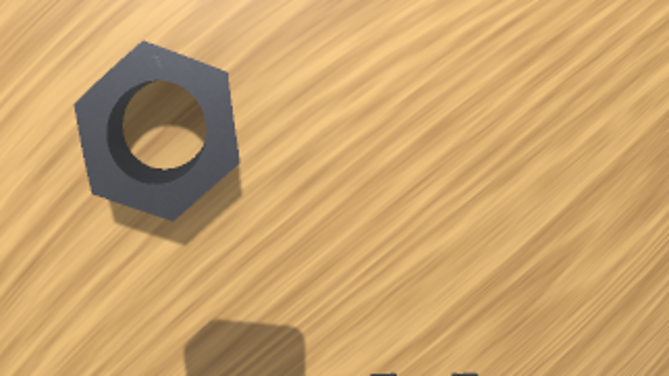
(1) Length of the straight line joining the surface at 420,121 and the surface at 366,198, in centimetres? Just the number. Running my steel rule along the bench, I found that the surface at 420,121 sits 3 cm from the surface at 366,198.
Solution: 3
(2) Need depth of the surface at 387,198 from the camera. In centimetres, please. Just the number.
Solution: 16
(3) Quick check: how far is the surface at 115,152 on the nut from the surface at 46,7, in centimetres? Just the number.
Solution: 5
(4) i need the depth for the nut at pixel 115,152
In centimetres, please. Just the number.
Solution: 12
